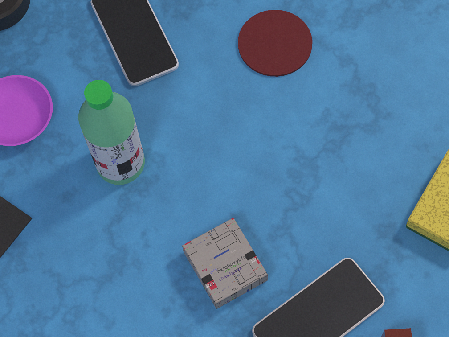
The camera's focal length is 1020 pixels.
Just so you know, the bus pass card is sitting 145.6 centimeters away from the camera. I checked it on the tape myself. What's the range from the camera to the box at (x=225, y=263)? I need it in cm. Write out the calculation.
Real size ≈ 7.2 cm
Endpoints: (198, 277), (251, 247)
Size in pixels = √((251 − 198)² + (277 − 247)²) = 61 px
Depth = focal length × real size ÷ size in pixels = 1020 × 7.2 ÷ 61 = 120.4 cm
